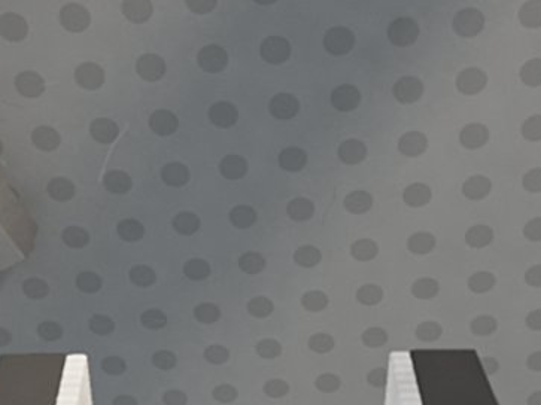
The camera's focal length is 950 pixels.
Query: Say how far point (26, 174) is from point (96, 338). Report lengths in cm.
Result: 8.5
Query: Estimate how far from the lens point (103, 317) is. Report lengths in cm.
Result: 40.6
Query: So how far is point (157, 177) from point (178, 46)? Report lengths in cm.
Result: 5.6
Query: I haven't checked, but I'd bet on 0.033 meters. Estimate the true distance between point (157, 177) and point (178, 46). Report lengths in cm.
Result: 5.6
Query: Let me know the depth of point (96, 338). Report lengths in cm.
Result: 41.2
